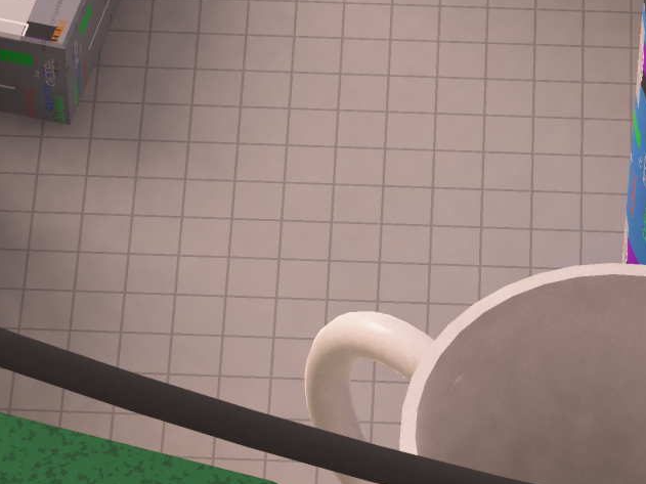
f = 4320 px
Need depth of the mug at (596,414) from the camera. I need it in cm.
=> About 92.5 cm from the camera.
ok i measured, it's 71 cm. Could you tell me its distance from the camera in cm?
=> It's 71 cm, as stated.
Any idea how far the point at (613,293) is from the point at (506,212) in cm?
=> I get 10.5 cm.
